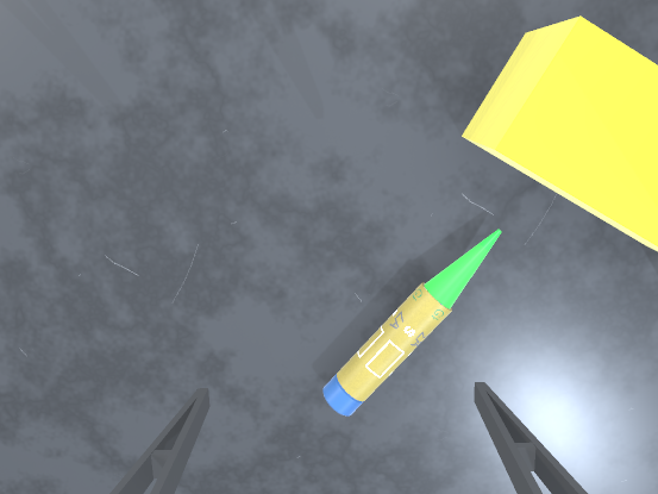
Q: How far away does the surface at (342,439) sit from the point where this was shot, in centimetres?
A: Around 27.6 cm.
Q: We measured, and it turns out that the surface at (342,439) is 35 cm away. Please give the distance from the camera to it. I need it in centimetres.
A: 35 cm.
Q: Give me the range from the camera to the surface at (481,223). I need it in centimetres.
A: Around 31 cm.
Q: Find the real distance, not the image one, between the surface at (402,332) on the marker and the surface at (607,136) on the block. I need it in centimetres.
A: Around 14.1 cm.
